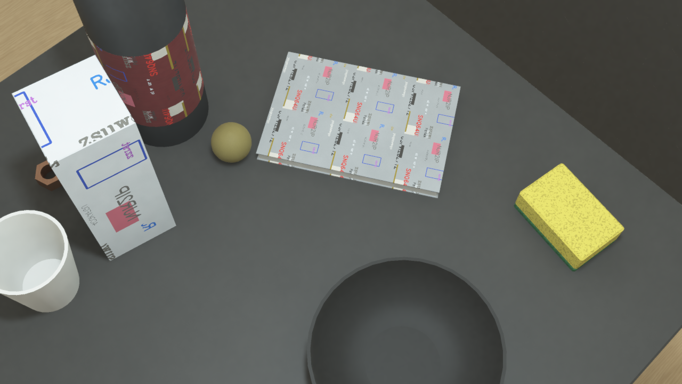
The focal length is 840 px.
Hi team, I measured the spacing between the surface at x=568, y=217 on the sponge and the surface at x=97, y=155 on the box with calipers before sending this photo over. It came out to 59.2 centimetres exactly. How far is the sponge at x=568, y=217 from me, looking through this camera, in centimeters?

Approximately 108.5 centimetres

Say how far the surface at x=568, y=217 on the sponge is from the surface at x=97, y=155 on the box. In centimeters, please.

59.2 centimetres

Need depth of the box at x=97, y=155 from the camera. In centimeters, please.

Approximately 88.7 centimetres

